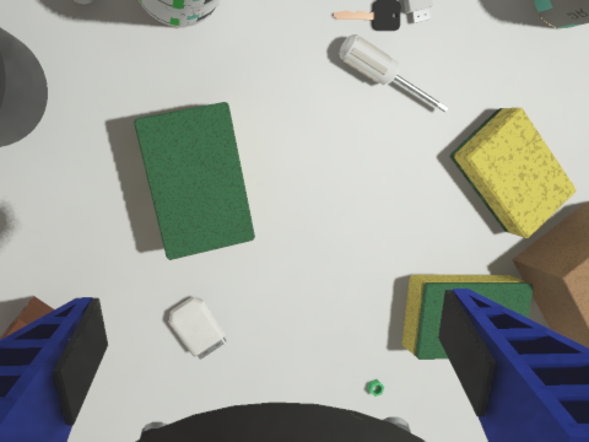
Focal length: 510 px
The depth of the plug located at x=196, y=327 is 410 mm.
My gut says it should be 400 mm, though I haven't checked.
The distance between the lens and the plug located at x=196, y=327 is 410 mm.
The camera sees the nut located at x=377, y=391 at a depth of 477 mm.
